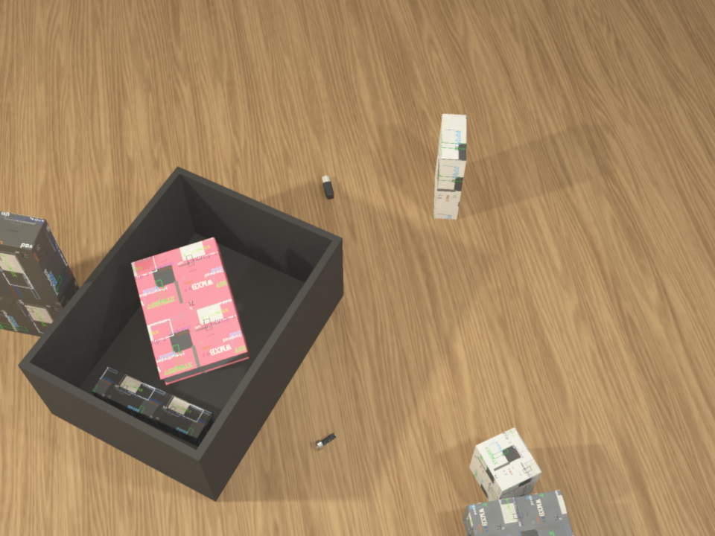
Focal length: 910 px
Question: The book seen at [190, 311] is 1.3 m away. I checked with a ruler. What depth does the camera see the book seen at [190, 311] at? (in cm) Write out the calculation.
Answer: Distance ≈ 130.0 cm (given)
No estimate is needed, so the answer is 130.0 cm.
